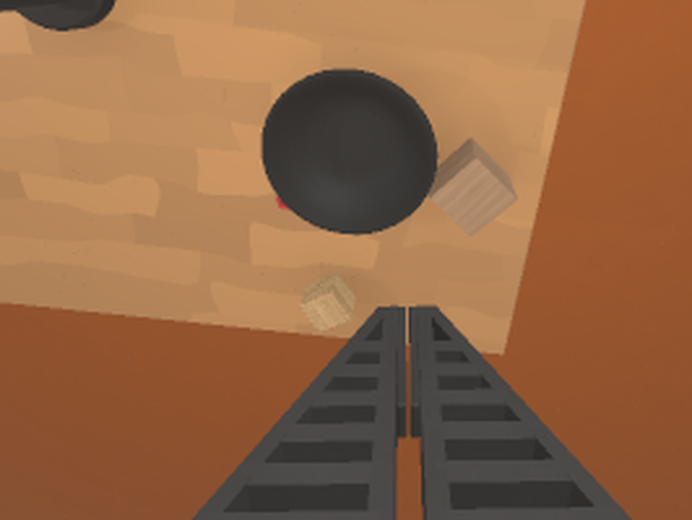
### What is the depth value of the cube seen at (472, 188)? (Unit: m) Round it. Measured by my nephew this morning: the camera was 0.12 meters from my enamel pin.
about 0.36 meters

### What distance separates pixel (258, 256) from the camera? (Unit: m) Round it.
about 0.5 meters

